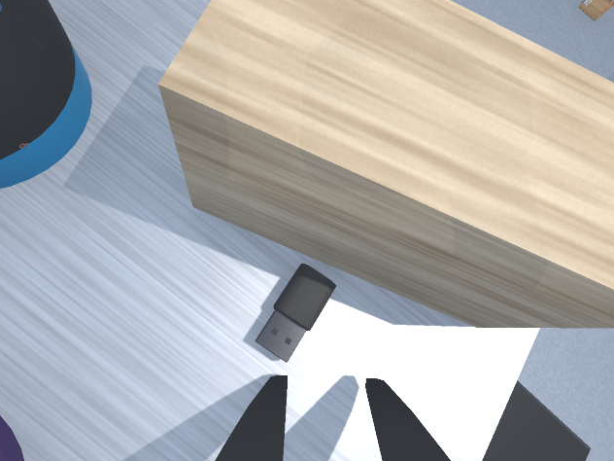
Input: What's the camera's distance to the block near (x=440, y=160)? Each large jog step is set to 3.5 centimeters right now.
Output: 6.9 centimeters.
